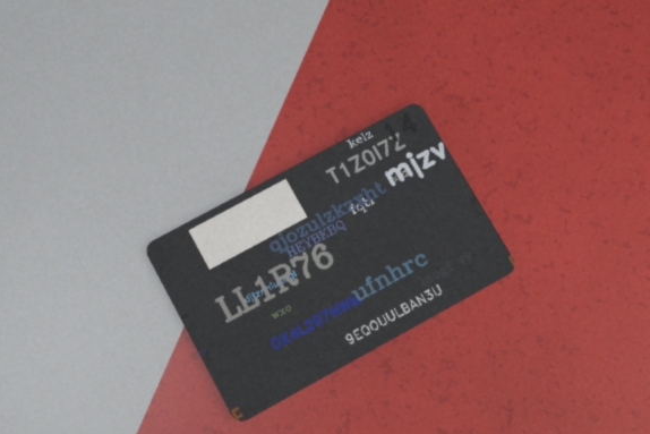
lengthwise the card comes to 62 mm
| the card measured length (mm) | 62 |
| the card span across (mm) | 39 |
